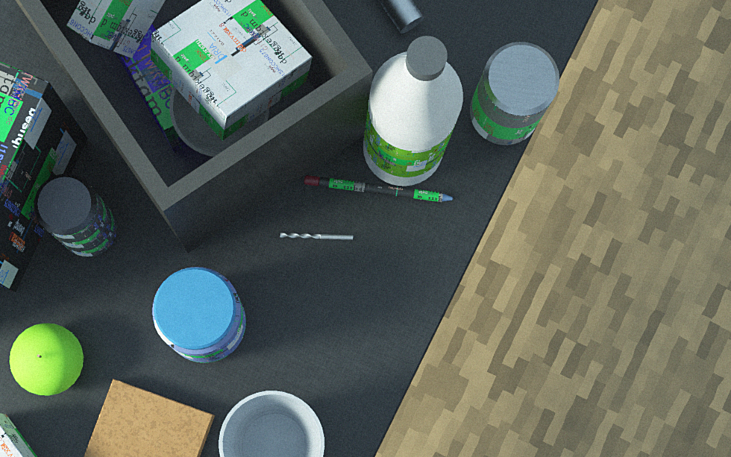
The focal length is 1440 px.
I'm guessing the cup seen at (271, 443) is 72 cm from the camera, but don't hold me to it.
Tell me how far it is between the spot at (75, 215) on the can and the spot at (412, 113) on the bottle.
29.9 cm.

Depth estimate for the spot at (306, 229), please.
135 cm.

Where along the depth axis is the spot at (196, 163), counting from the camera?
135.4 cm.

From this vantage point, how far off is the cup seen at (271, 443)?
131.2 cm.

